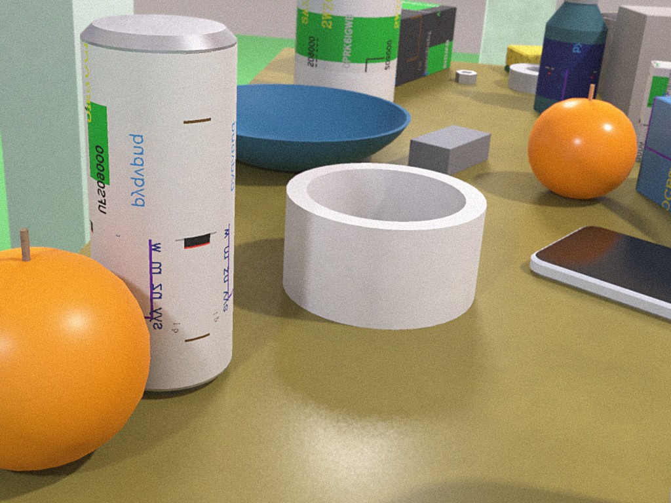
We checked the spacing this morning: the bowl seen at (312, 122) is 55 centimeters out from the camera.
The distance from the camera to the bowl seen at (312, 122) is 55 centimeters.
